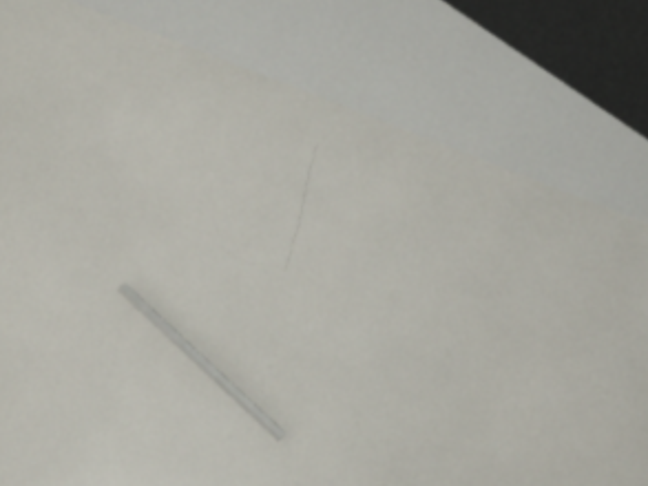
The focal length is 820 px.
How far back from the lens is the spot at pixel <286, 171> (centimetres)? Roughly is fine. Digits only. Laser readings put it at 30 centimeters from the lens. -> 30
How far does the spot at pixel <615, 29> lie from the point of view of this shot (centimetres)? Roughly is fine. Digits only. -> 70
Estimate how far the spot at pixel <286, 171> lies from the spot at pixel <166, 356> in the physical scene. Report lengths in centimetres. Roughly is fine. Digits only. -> 8
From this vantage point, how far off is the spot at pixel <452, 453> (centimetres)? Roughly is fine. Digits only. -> 27
